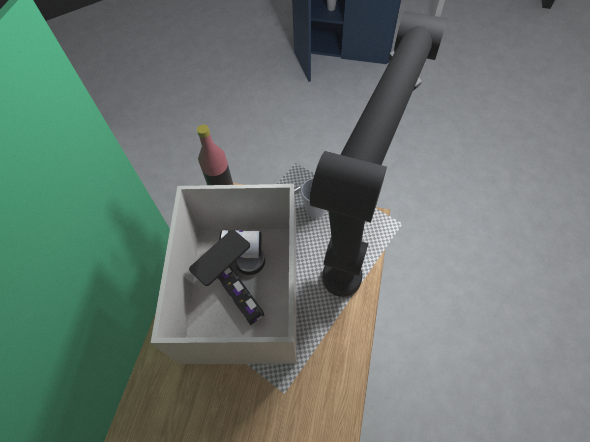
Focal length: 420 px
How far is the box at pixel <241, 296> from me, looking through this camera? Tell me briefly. It's 43.8 in away.
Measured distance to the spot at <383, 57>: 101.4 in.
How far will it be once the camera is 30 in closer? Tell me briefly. That comes to 71.4 in.
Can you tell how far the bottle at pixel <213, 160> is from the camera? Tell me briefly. Depth: 44.7 in.
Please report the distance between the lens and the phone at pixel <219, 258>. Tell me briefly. The camera is 42.4 in from the phone at pixel <219, 258>.
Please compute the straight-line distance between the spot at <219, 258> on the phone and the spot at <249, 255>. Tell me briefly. Straight line: 3.4 in.
